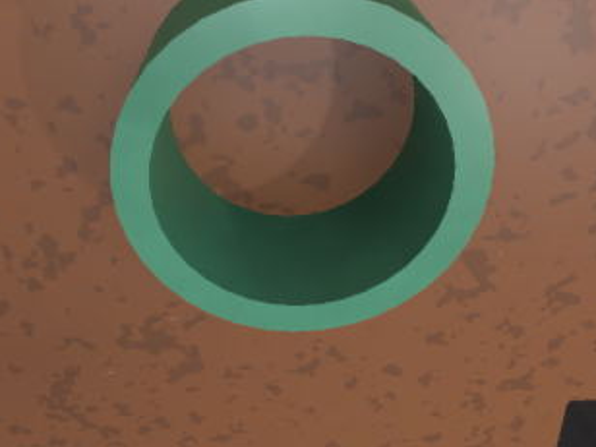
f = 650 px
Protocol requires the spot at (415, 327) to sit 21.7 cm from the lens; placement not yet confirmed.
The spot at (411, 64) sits 14.8 cm from the camera.
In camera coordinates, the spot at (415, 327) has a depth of 25.5 cm.
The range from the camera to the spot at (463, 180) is 16.5 cm.
